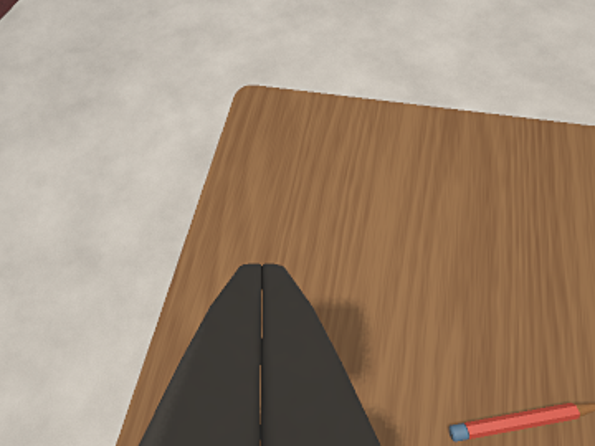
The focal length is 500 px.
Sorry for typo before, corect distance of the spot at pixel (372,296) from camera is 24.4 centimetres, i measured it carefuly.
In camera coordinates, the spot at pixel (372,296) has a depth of 24.4 centimetres.
